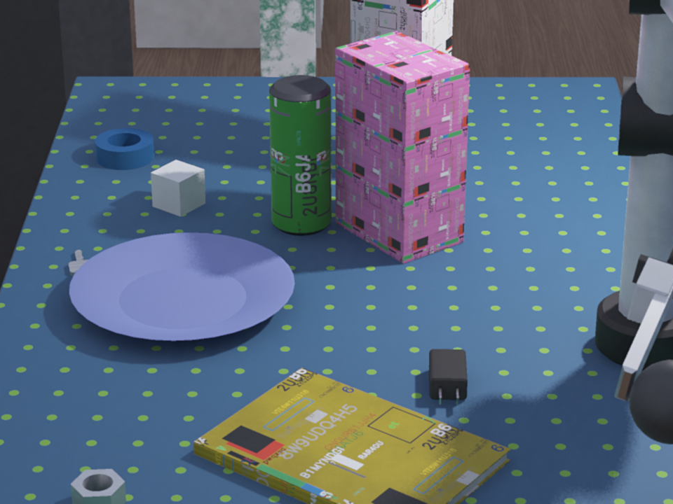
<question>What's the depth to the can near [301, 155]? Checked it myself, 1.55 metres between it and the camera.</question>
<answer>1.55 metres</answer>
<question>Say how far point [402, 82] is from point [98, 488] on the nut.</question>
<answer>0.43 metres</answer>
